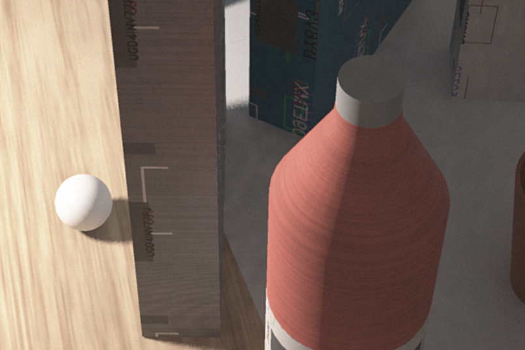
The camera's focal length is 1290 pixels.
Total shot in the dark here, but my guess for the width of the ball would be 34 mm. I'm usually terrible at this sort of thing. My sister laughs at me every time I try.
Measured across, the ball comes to 39 mm.
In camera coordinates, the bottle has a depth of 602 mm.
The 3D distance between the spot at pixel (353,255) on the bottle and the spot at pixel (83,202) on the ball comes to 329 mm.
